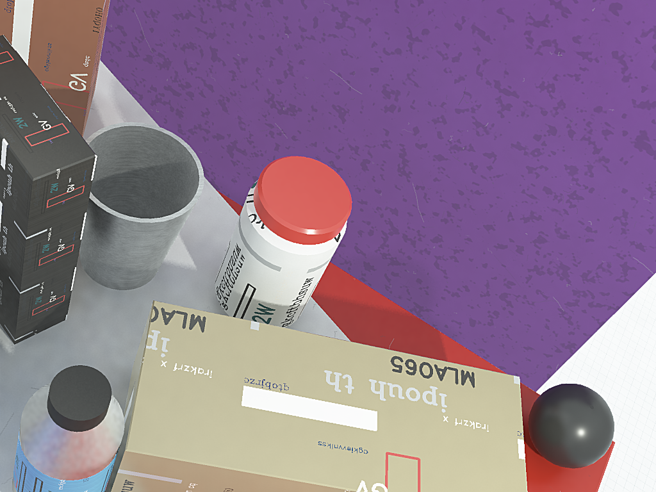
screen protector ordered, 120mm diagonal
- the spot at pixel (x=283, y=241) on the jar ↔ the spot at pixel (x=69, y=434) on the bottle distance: 175mm
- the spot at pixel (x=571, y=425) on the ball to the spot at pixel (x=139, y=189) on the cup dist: 323mm
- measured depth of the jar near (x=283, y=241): 606mm
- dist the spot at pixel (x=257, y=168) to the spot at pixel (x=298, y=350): 551mm
